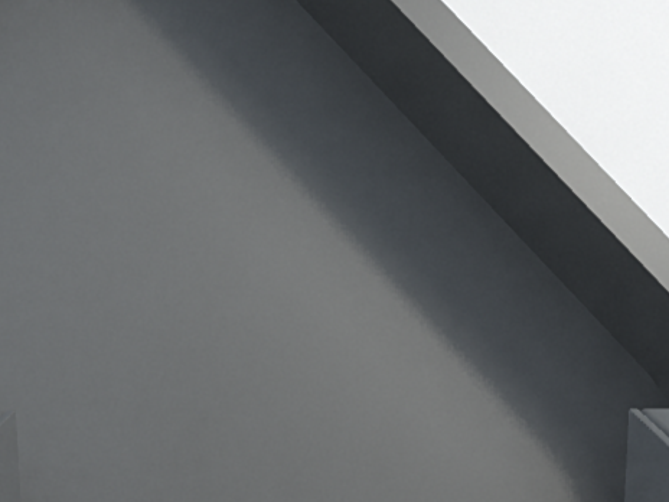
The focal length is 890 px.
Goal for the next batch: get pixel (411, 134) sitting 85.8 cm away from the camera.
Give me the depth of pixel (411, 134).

Around 19.9 cm.

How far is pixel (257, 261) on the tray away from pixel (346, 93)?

Around 4.3 cm.

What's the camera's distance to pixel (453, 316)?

Around 19.3 cm.

